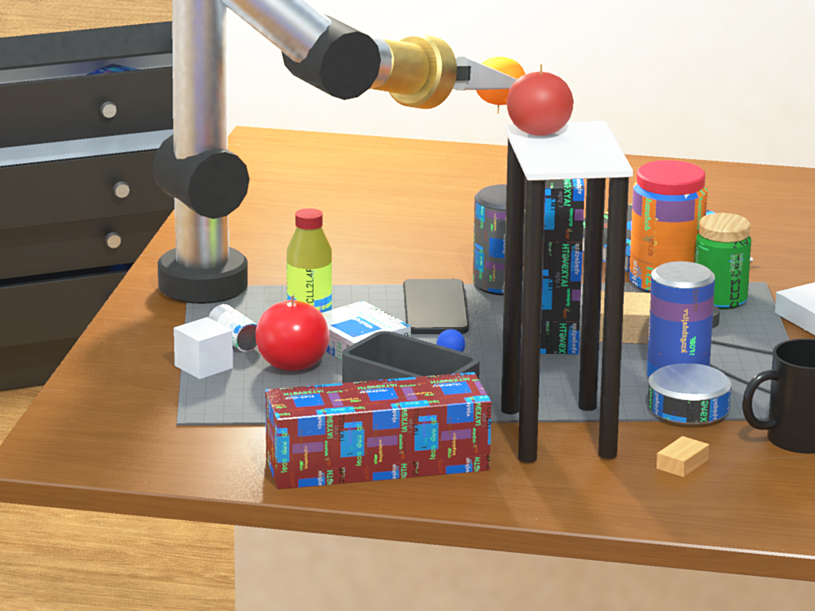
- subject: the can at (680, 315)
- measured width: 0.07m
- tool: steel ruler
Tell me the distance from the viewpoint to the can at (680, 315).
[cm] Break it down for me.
True size = 7.0 cm (from the question)
Opposite edges: (650, 319), (712, 322)
Apparent size = sqrt((712 - 650)**2 + (322 - 319)**2) = 62 px
Focal length ~ 2830 px
Depth = focal length * true size / apparent size = 2830 * 7.0 / 62 = 319.5 cm
